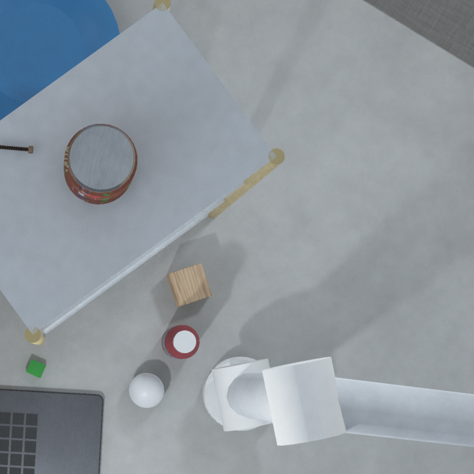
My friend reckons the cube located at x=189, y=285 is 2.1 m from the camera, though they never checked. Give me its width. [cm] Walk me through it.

Depth: about 240.9 cm
Edges: (171, 290), (206, 279)
Apparent size = sqrt((206 - 171)^2 + (290 - 279)^2) = 37 px
Focal length: about 1740 px
Physical size = depth * apparent size / focal length = 240.9 * 37 / 1740 = 5.1 cm
